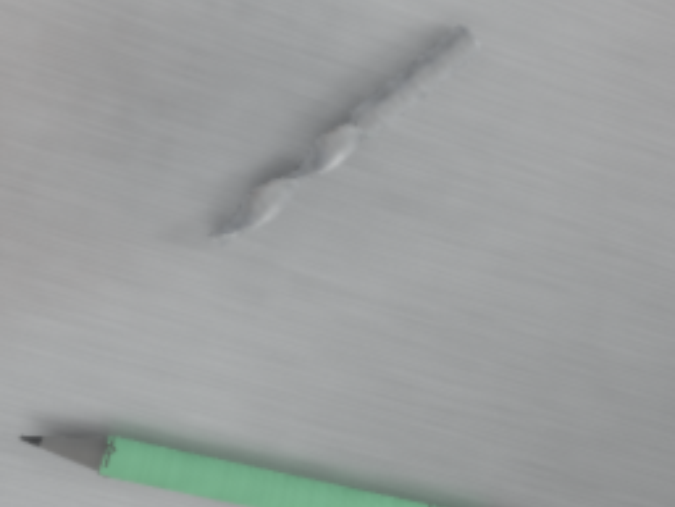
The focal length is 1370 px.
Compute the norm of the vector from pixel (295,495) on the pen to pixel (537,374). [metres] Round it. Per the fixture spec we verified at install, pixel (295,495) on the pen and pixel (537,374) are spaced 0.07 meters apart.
0.07 meters

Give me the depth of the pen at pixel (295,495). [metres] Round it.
~0.36 meters

